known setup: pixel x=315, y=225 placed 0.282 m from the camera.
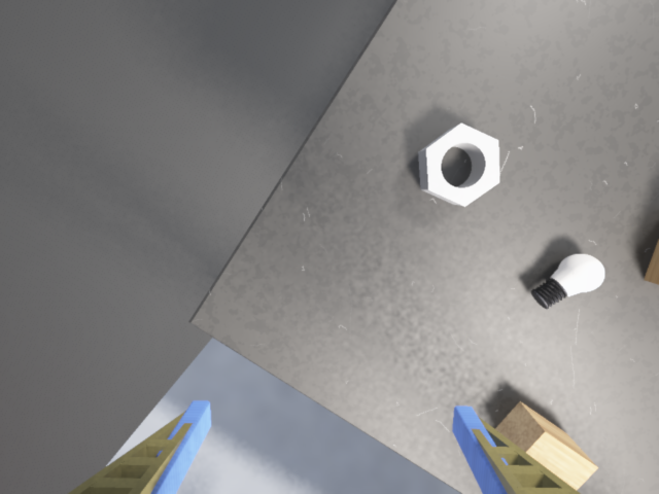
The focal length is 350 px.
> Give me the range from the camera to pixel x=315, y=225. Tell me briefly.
Depth: 0.282 m.
